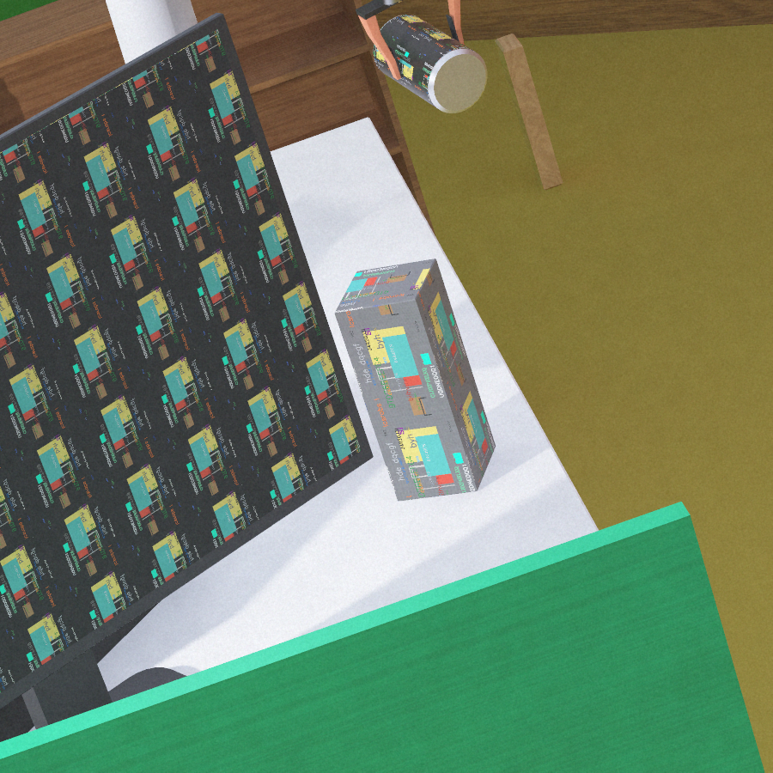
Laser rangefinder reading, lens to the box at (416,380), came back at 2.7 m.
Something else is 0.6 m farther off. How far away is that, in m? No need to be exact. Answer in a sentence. That comes to 3.3 m.
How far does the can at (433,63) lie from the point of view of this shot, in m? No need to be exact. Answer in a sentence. The depth is 3.2 m.
